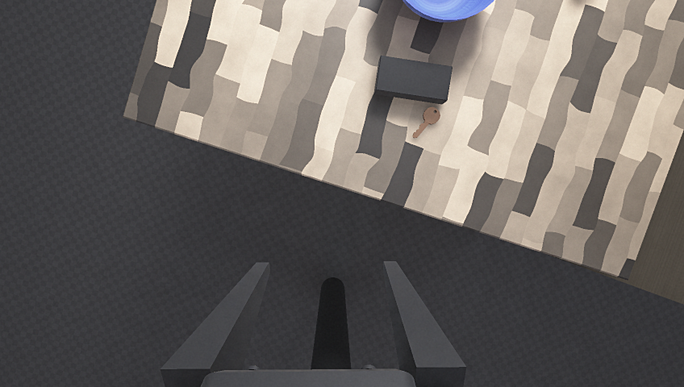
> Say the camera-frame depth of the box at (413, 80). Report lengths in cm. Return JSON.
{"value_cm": 38.1}
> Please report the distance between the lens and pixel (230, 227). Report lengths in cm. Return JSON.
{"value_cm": 118.1}
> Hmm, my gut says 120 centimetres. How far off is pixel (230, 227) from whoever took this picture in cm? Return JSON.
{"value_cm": 118.1}
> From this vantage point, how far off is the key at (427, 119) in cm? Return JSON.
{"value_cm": 40.1}
